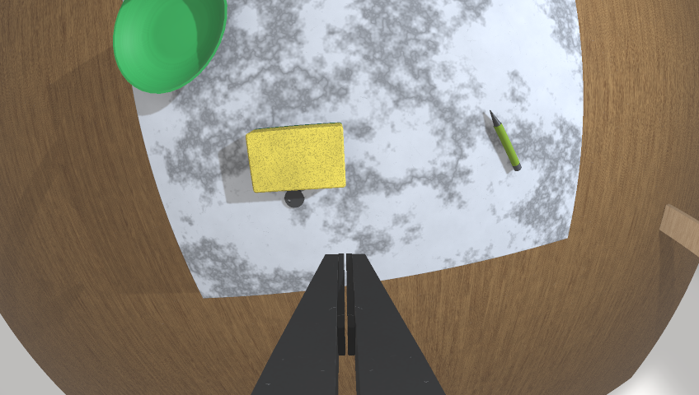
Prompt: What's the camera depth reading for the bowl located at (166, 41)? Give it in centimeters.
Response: About 28.6 cm.

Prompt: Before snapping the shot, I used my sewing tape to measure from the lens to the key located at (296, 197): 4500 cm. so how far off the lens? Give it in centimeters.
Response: That 4500 cm doesn't fit this picture. I'd estimate 37.5 cm.

